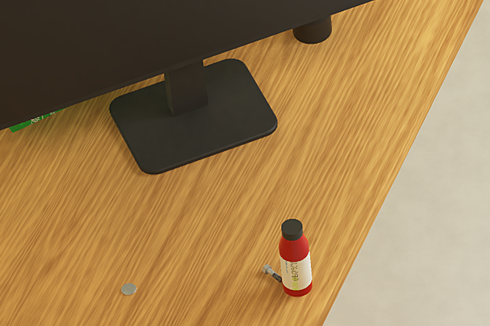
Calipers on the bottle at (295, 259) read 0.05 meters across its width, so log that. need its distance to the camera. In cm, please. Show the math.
True span ≈ 5.0 cm, as given
Edge pixels: (279, 259), (309, 256)
Apparent span = √((309 − 279)² + (259 − 256)²) = 30 px
Focal length ≈ 3430 px
Distance from the camera = focal length × true span / apparent span = 3430 × 5.0 / 30 = 571.7 cm
